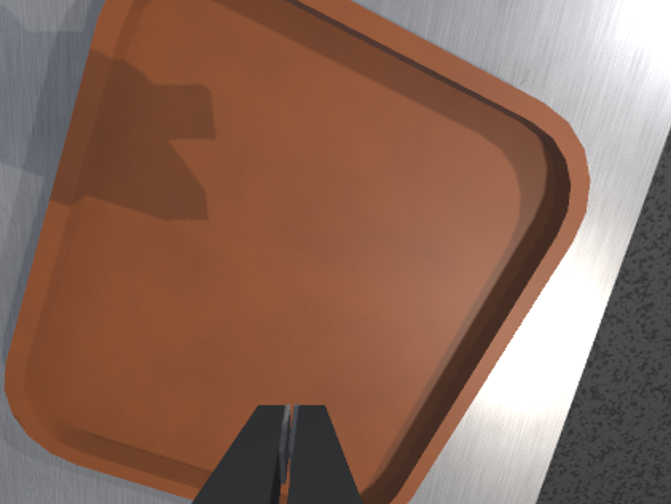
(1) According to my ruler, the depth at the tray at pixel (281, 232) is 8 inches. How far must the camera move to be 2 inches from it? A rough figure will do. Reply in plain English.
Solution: That would be 6 inches.
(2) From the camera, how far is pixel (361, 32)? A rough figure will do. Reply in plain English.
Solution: Depth: 7 inches.
